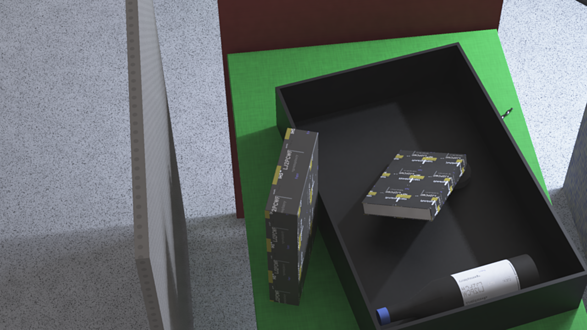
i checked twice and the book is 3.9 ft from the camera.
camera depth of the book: 3.9 ft.
